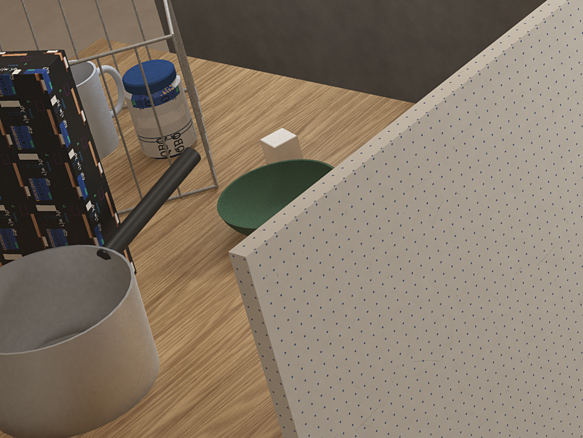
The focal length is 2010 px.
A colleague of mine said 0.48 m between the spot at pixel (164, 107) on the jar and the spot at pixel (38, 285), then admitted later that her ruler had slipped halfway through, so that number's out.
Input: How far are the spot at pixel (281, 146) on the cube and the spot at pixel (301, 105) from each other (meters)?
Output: 0.16 m
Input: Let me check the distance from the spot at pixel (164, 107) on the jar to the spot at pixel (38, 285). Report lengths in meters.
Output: 0.39 m
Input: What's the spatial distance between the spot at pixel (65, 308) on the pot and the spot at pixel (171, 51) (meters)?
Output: 0.89 m
